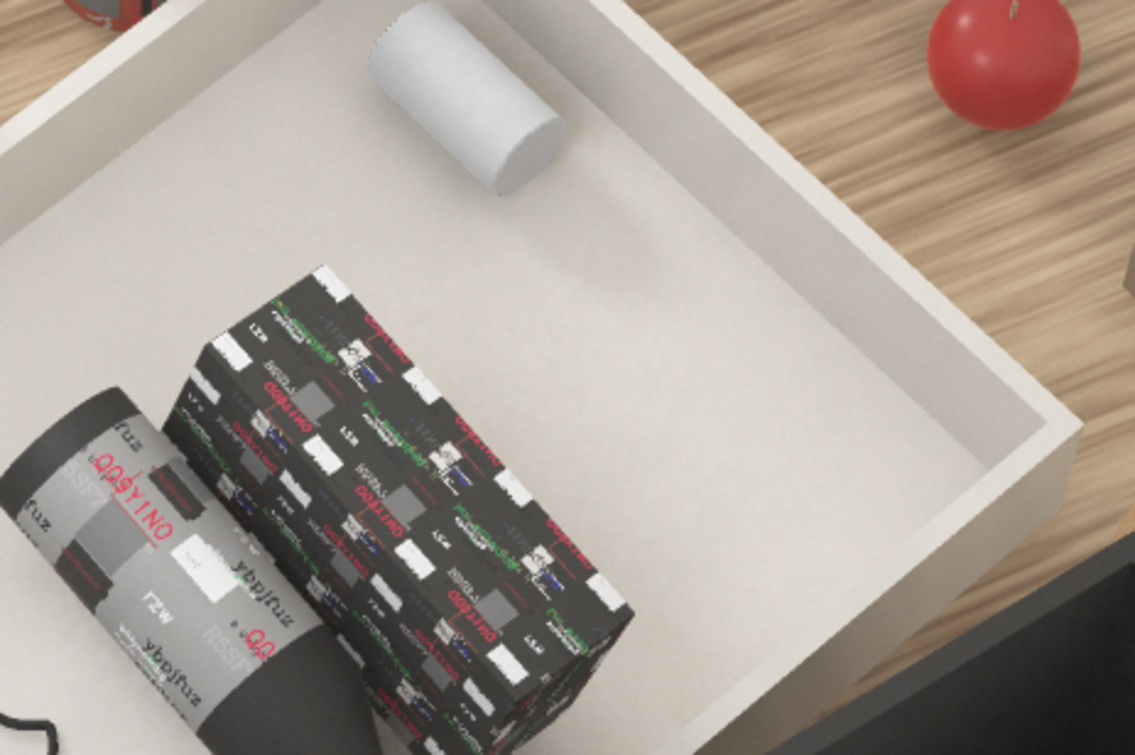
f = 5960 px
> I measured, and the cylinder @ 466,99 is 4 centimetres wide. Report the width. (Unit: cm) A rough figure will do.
4
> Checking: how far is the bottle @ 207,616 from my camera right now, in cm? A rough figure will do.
218
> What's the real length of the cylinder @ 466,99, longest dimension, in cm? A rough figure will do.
8
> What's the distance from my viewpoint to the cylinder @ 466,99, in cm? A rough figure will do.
237
